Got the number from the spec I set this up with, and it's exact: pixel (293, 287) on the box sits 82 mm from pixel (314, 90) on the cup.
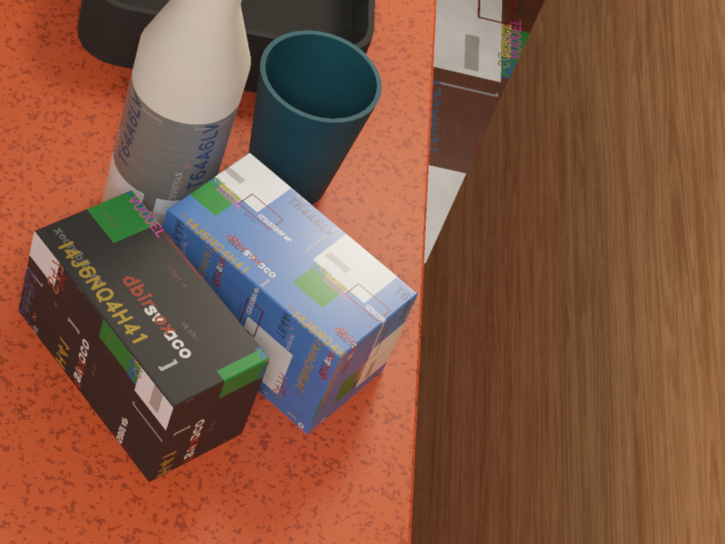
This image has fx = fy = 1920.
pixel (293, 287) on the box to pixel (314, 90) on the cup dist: 82 mm
